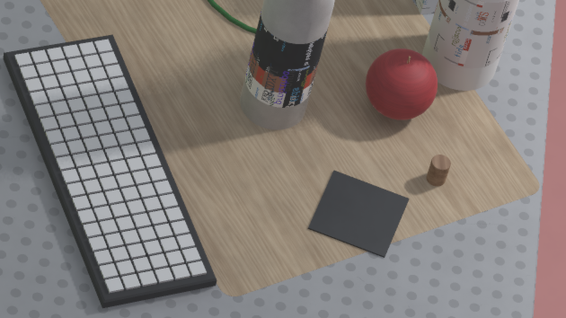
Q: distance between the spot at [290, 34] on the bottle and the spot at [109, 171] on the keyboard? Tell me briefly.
Around 0.25 m.
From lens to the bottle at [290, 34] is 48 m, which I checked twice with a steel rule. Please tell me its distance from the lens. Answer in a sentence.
Roughly 3.62 m. The 48 m figure must have the wrong number or unit.
